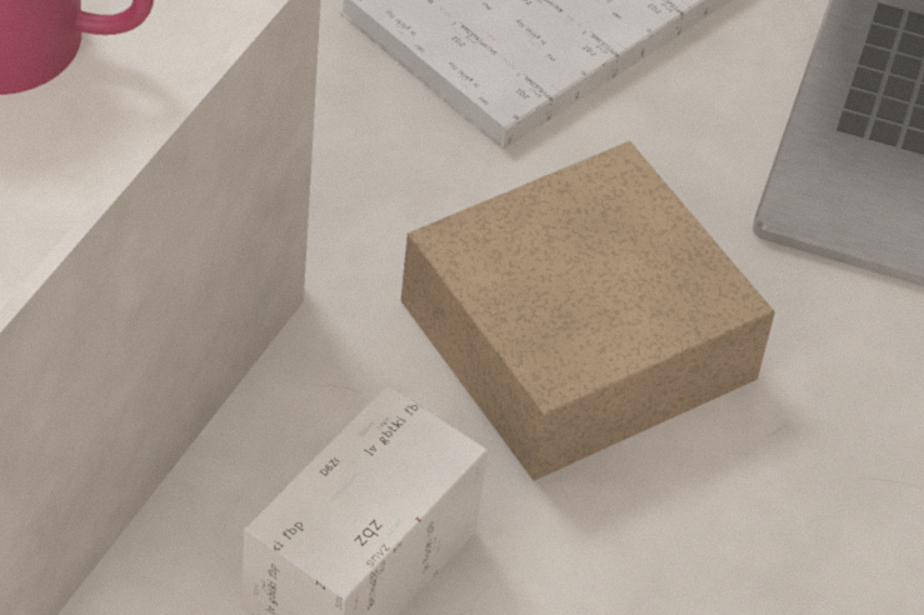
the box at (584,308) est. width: 0.16 metres
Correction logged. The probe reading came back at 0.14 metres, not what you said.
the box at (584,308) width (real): 0.14 metres
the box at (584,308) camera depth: 1.33 metres
